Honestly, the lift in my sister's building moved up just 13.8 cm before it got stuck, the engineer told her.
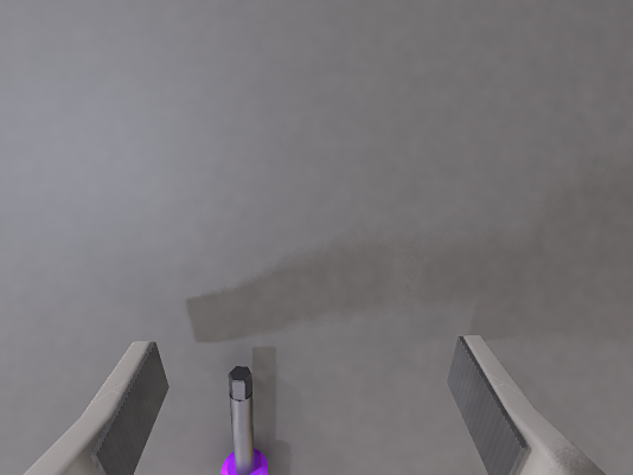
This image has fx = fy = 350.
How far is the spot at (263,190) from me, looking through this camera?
I'd estimate 10.7 cm.
